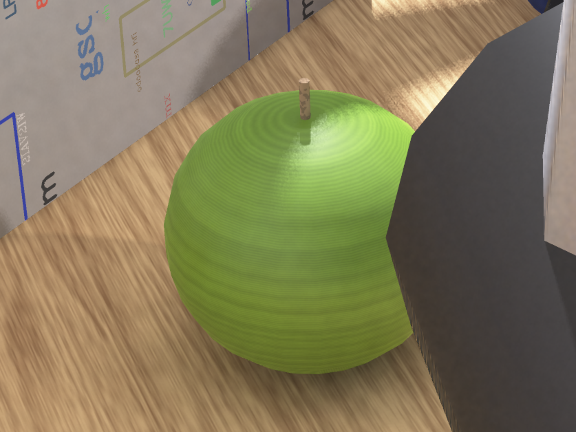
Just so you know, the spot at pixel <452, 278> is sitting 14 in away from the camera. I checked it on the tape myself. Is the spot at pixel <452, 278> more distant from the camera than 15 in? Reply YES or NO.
NO
